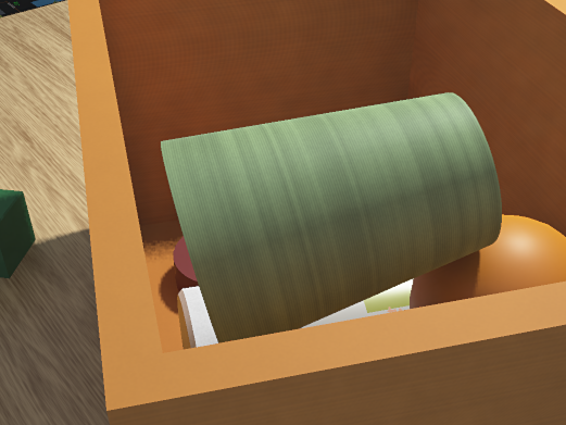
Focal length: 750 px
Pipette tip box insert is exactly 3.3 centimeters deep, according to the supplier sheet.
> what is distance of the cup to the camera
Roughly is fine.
about 20 centimeters
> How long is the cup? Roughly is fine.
about 9 centimeters
